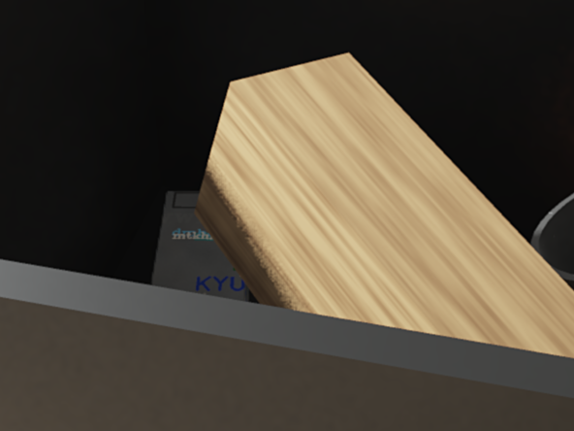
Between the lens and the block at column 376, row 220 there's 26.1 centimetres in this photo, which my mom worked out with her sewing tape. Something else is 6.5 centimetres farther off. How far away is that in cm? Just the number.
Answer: 32.6
